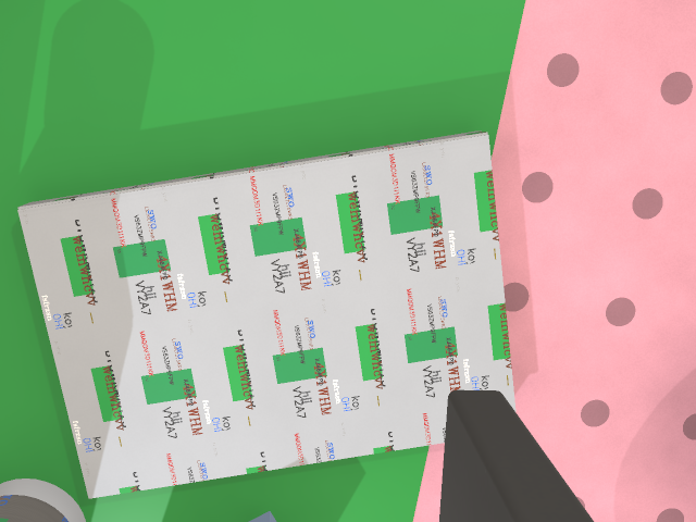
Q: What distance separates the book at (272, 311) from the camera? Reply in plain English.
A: The camera sees the book at (272, 311) at a depth of 315 millimeters.
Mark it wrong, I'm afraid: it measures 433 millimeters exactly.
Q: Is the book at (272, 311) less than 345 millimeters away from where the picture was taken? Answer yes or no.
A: no
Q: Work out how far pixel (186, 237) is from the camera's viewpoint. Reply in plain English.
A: Pixel (186, 237) sits 419 millimeters from the camera.
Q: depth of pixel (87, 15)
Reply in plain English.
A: In camera coordinates, pixel (87, 15) has a depth of 408 millimeters.
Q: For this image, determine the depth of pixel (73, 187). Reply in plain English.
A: The depth at pixel (73, 187) is 429 millimeters.
